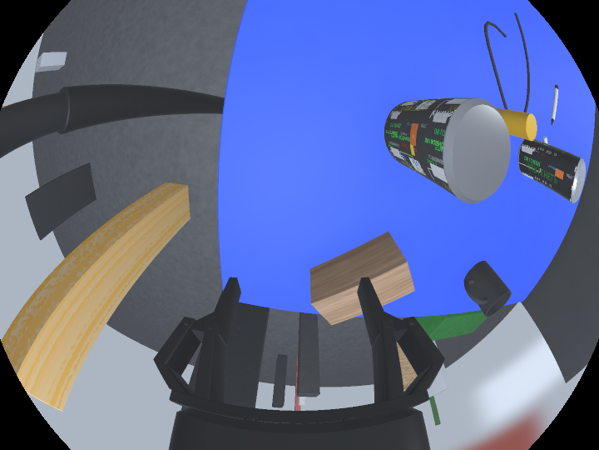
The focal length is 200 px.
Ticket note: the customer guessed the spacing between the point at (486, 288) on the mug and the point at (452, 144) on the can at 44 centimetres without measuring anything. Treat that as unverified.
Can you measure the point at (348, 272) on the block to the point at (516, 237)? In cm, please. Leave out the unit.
40.4
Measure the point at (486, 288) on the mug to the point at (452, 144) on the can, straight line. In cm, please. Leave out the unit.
32
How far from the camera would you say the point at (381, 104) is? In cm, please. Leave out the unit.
16.7
